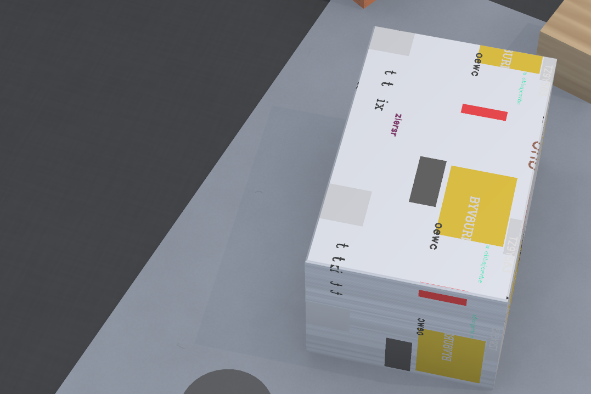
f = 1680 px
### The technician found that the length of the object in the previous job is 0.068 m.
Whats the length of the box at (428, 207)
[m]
0.137 m.

